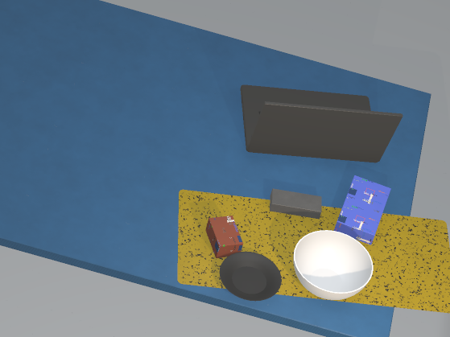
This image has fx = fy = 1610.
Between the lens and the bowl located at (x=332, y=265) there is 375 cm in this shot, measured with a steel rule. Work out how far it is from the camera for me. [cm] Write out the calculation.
Depth = 375.0 cm (your figure)
There's nothing to calculate: the depth is 375.0 cm.
